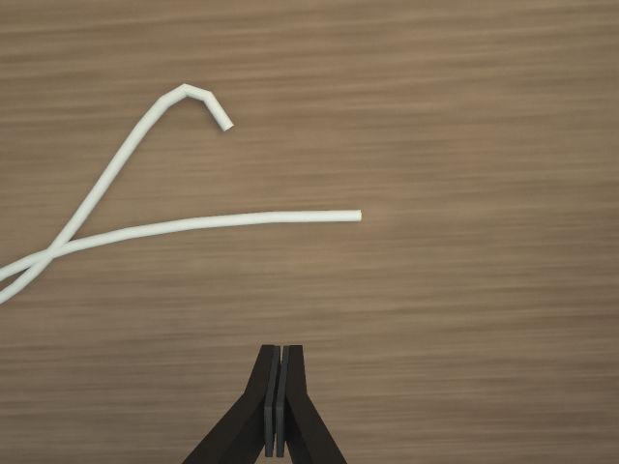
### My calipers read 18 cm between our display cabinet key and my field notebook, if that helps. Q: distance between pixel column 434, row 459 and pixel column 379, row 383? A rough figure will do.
7 cm.

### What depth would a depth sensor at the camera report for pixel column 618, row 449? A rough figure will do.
29 cm.

